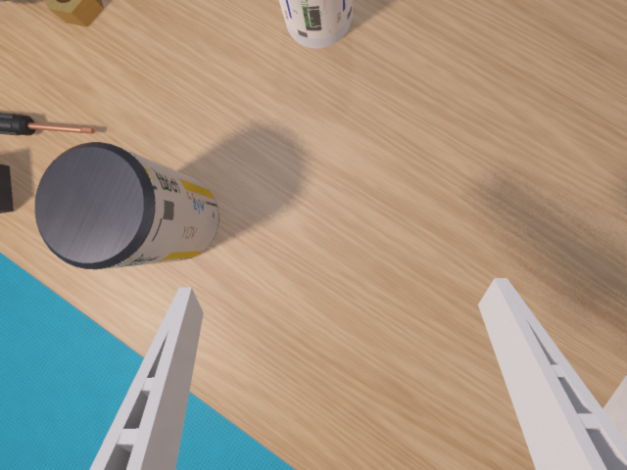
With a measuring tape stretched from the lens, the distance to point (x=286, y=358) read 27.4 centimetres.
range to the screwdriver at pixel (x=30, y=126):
28.7 centimetres
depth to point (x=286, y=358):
27.4 centimetres
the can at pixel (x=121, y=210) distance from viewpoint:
18.3 centimetres
